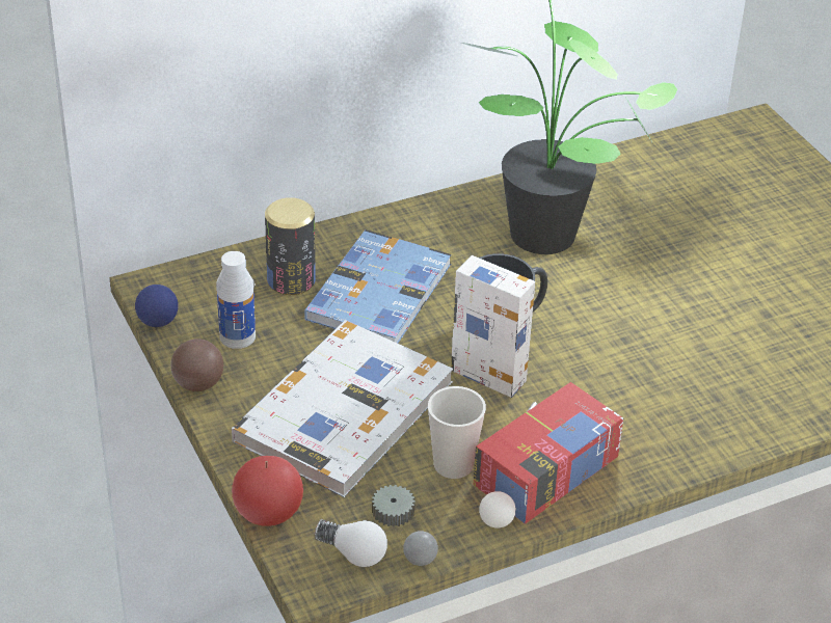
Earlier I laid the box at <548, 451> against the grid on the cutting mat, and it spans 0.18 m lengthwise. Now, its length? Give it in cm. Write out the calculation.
Actual span ≈ 18.0 cm, as given
So the length is 18.0 cm.
